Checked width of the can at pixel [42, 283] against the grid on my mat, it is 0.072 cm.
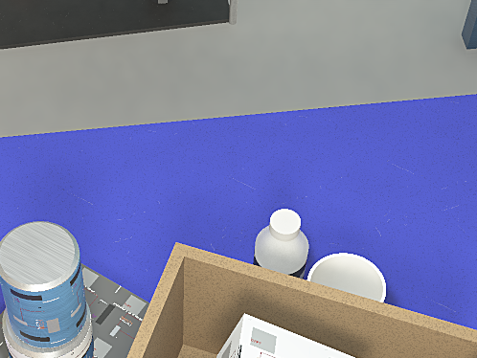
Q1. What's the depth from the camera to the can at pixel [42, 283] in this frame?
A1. 0.954 meters or so.

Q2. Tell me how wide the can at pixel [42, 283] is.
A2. 0.072 cm can't be right. It looks like about 0.072 meters.

